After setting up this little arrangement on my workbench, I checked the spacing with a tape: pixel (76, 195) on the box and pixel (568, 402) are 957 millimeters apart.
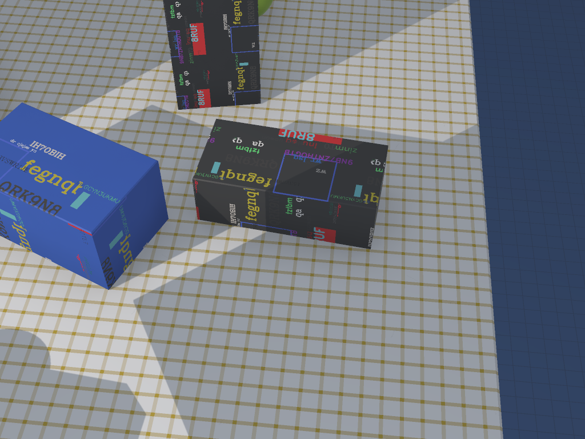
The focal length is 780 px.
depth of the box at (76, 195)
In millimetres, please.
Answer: 518
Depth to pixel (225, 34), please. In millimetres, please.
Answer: 611
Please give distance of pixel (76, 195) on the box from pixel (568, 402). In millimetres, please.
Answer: 957
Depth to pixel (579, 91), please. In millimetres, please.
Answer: 1684
